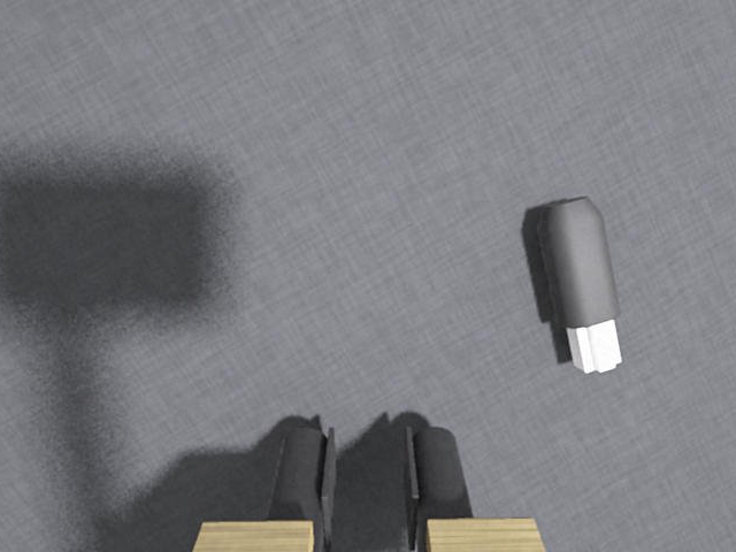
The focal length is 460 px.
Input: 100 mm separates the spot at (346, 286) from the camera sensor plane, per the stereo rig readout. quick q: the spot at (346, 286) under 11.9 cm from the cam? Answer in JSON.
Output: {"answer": true}
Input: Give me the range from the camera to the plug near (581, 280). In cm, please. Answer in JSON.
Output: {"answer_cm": 9.4}
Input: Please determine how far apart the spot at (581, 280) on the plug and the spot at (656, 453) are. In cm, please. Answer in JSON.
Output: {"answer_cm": 5.5}
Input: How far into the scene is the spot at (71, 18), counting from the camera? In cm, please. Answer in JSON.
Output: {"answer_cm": 8.9}
